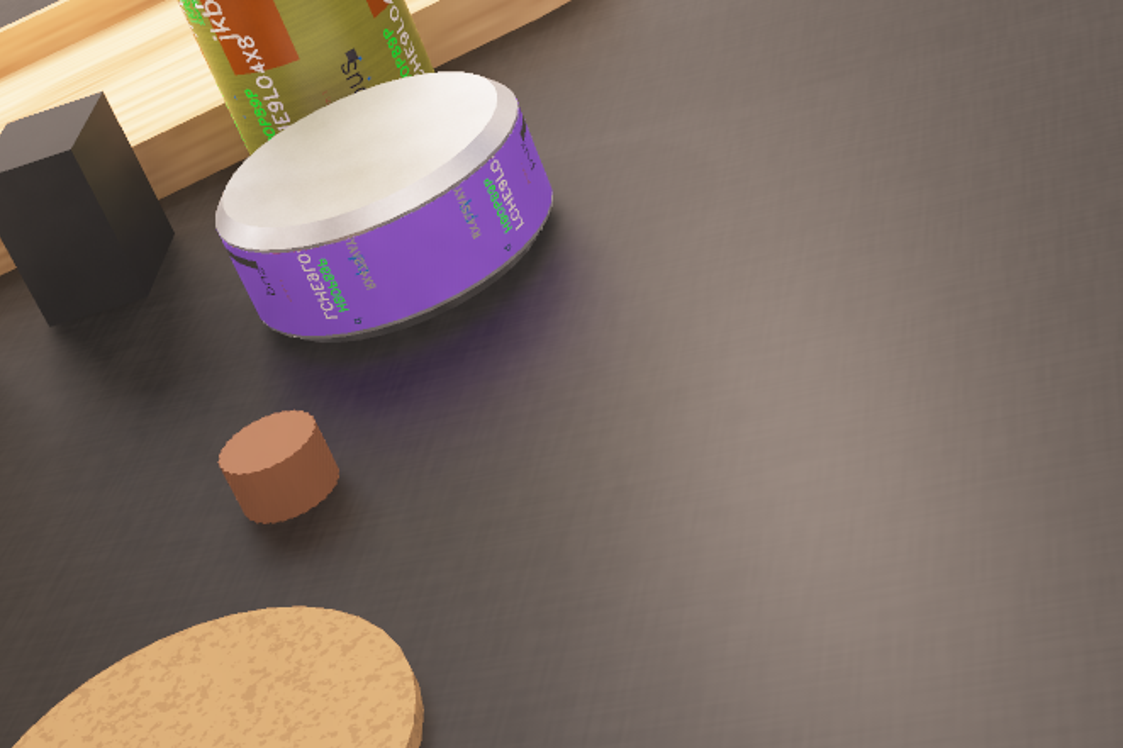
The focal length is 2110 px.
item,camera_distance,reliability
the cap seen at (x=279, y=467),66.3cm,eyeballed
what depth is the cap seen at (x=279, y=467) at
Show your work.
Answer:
Real span ≈ 2.3 cm
Edge pixels: (233, 489), (324, 444)
Span in the image = √((324 - 233)² + (489 - 444)²) = 102 px
Depth = focal length · real span / span in the image = 2110 · 2.3 / 102 = 47.6 cm
